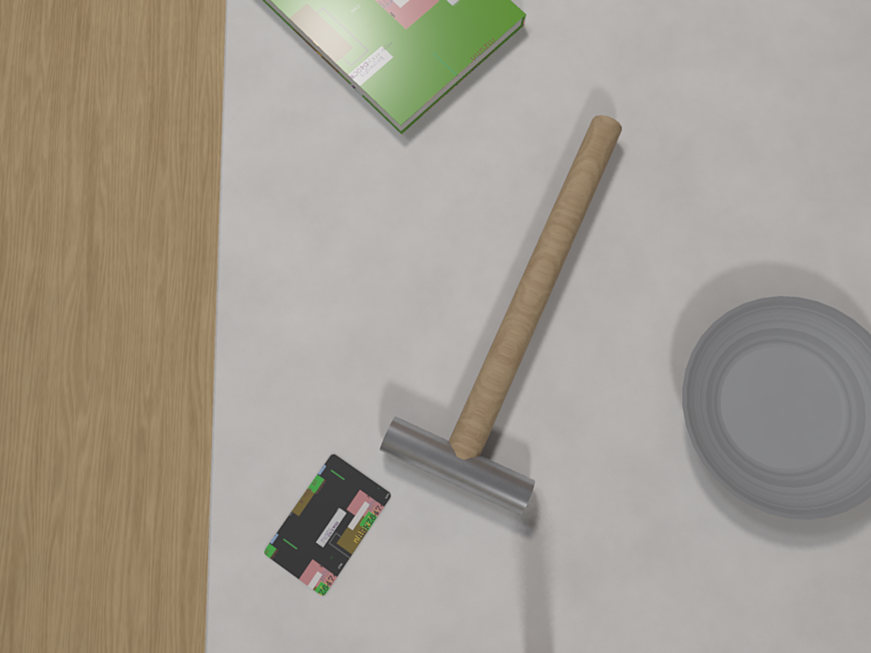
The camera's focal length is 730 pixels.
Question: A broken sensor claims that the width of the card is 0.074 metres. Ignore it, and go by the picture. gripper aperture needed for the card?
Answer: 0.054 metres.

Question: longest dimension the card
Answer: 0.086 metres.

